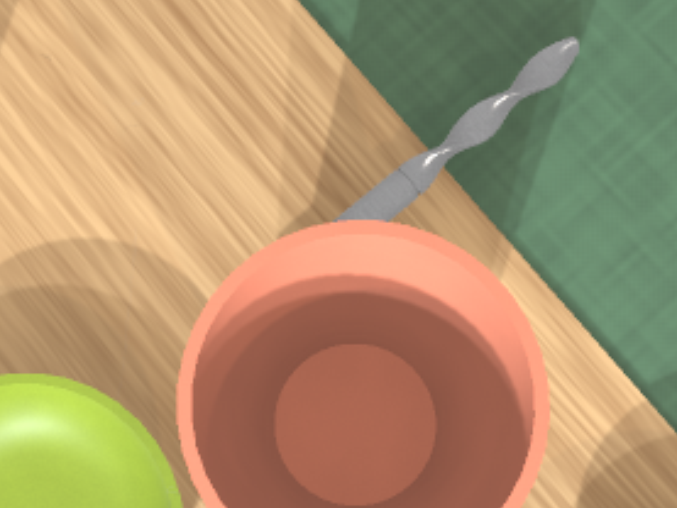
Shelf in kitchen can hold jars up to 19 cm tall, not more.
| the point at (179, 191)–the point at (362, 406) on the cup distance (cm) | 8.6 |
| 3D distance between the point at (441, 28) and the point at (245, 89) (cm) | 6.4 |
